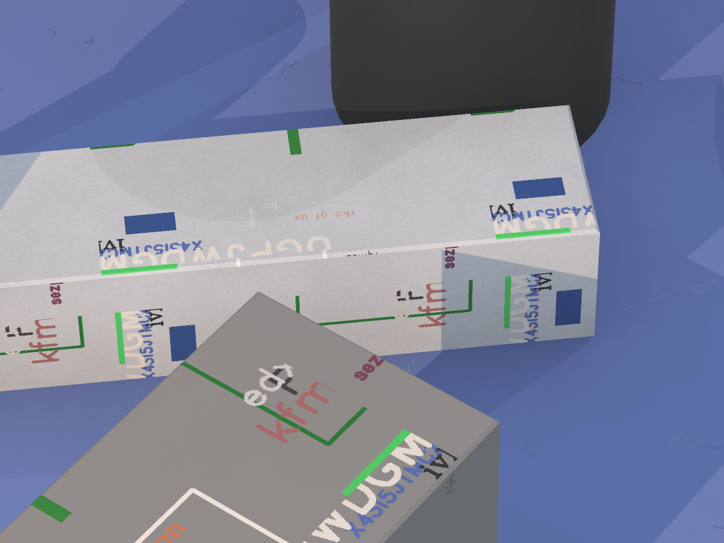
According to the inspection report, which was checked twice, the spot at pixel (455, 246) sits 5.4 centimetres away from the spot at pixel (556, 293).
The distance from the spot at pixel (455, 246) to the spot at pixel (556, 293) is 5.4 centimetres.
